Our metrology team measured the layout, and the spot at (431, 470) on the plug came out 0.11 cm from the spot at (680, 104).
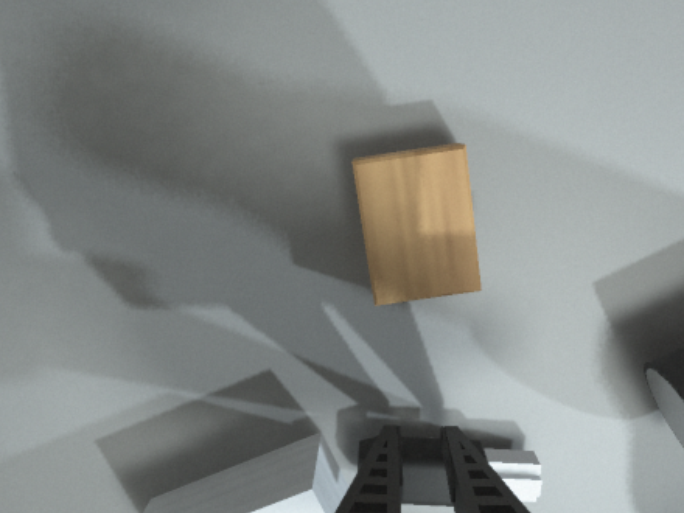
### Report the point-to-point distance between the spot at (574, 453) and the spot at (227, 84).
0.14 metres

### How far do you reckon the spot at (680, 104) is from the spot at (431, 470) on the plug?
I think there's been a mix-up: it looks like 0.113 metres, not 0.11 cm.

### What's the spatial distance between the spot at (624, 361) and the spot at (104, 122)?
0.152 metres

